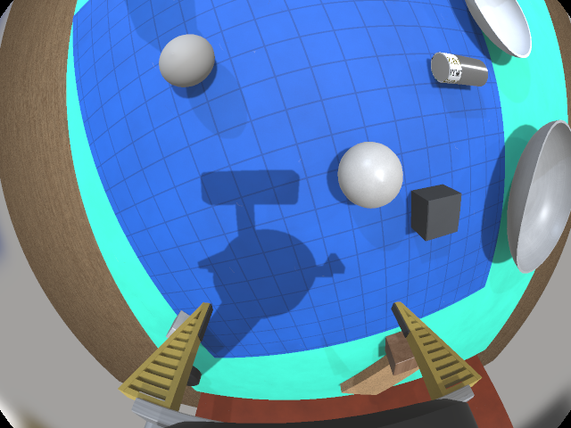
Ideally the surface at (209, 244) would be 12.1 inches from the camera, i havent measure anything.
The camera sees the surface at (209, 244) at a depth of 7.4 inches.
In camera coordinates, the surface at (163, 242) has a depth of 7.4 inches.
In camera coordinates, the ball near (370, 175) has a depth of 4.6 inches.
